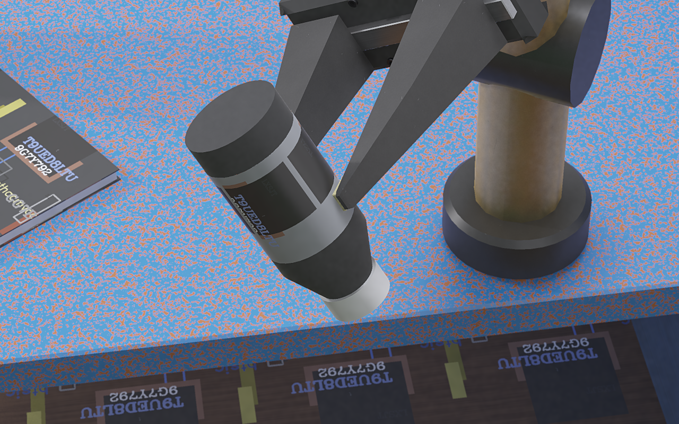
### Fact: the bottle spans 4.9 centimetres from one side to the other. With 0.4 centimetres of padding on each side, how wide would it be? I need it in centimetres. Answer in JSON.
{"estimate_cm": 5.7}

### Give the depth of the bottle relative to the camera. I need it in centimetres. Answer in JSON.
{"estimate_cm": 88.5}

